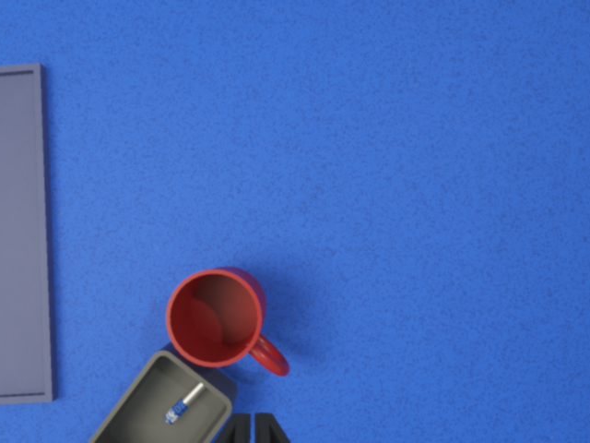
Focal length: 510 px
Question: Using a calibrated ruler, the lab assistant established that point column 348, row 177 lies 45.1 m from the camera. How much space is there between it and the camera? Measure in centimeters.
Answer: It looks closer to 45.1 cm, so I'd double-check that 45.1 m.

